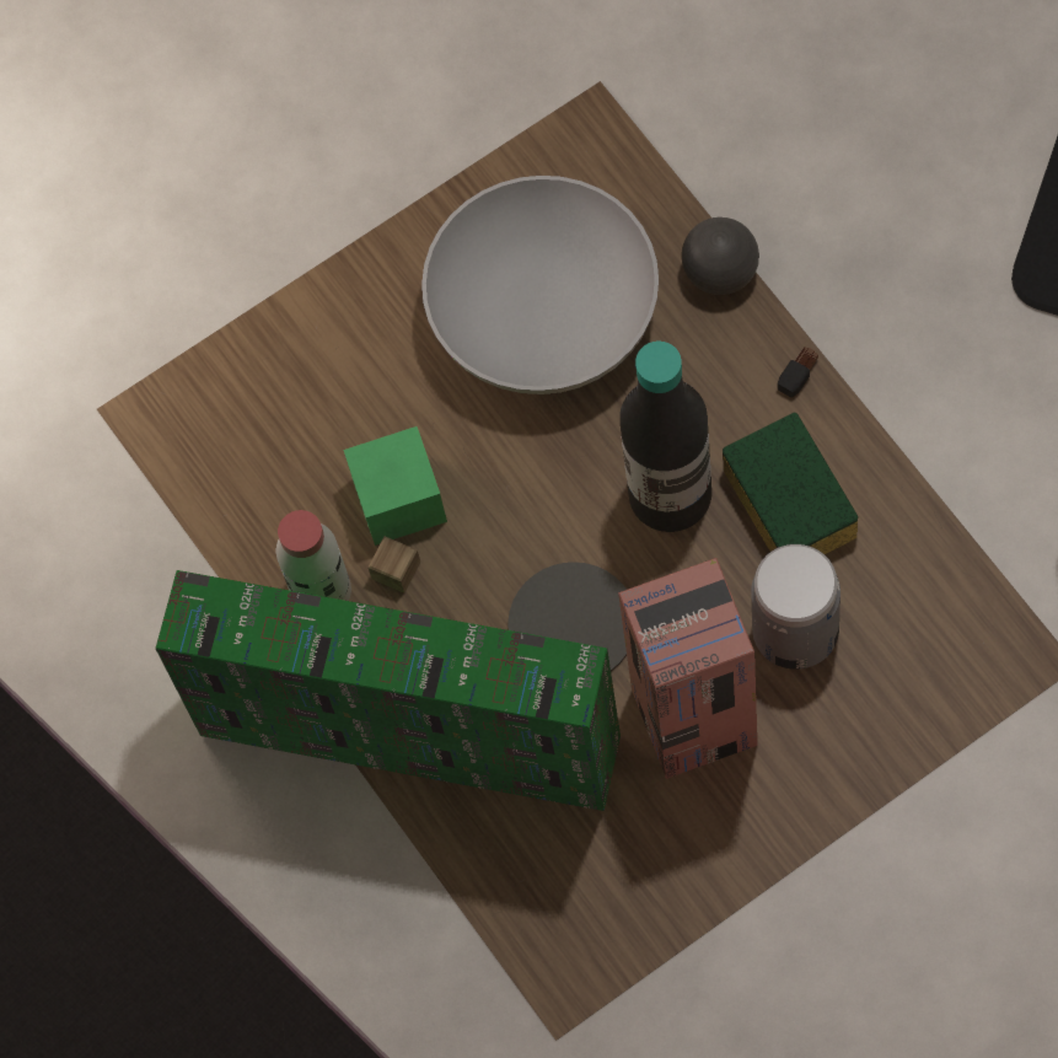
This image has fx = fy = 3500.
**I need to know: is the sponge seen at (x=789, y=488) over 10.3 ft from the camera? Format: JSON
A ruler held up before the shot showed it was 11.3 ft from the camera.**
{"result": true}

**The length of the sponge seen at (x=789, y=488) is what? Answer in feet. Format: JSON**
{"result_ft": 0.5}

